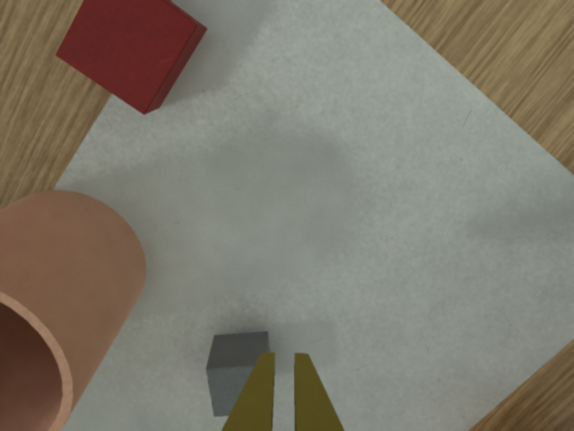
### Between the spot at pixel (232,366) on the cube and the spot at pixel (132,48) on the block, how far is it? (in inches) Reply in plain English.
Around 5.1 in.

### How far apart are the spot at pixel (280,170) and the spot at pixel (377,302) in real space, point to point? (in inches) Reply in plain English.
Roughly 3 in.

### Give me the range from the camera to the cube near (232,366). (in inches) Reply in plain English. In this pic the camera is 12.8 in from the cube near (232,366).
That's 12.8 in.

